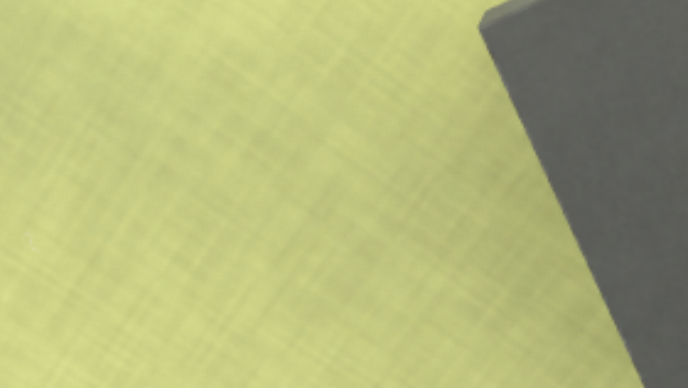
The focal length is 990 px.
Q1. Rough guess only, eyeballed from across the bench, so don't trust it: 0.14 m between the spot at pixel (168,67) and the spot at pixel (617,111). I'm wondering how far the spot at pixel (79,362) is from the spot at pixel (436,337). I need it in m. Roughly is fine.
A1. 0.11 m

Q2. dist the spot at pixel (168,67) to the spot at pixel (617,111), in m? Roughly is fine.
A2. 0.13 m

